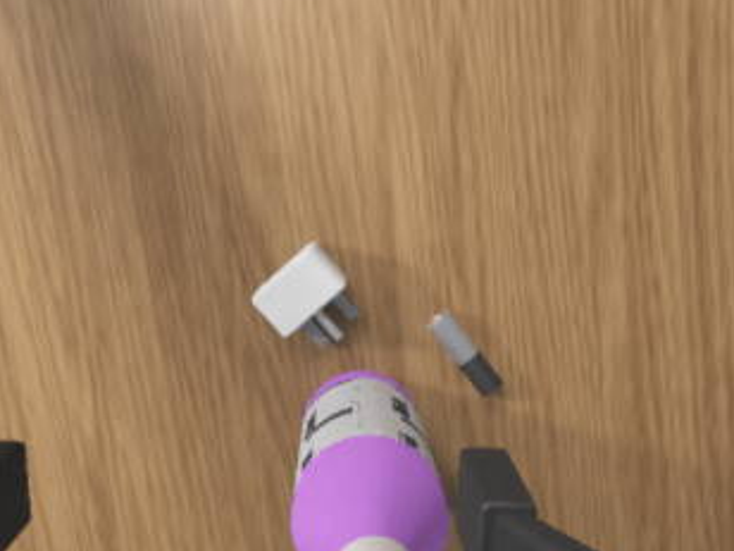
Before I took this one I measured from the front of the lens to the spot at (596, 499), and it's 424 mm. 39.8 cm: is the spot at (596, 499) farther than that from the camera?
yes

